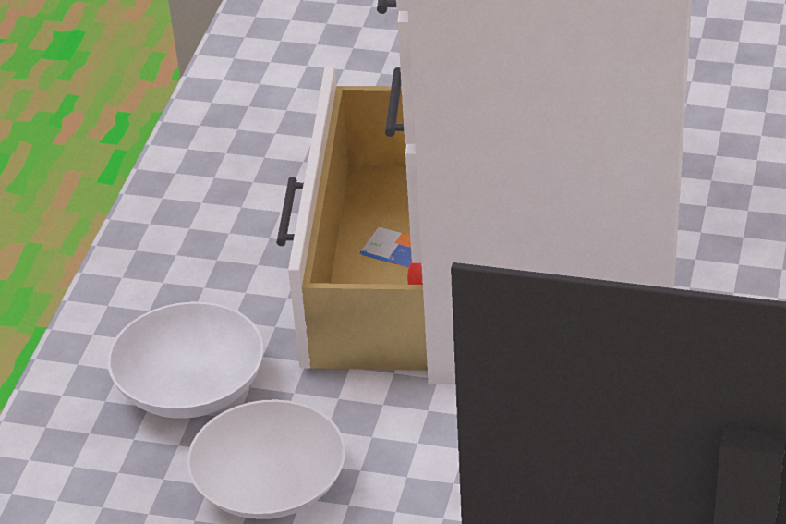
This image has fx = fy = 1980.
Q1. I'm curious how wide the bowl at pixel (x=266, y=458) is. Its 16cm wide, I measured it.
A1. 16cm.

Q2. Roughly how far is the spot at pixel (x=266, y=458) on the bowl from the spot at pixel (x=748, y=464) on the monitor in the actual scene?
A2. Approximately 59cm.

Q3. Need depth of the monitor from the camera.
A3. Approximately 170cm.

